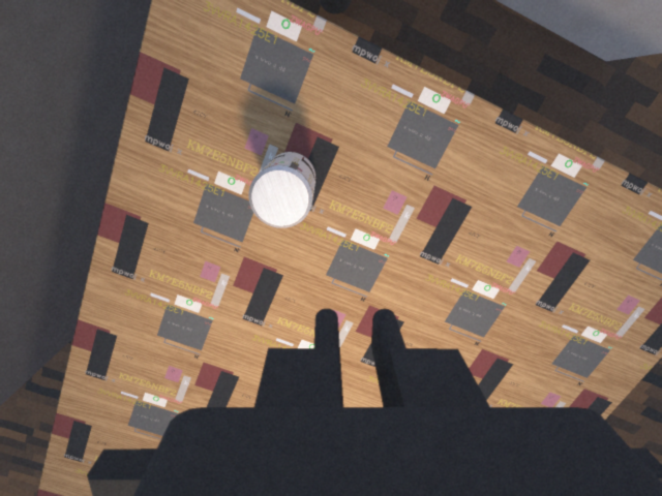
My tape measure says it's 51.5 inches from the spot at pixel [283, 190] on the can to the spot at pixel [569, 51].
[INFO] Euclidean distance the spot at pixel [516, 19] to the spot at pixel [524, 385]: 45.1 inches
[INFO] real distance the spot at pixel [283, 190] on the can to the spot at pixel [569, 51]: 51.5 inches
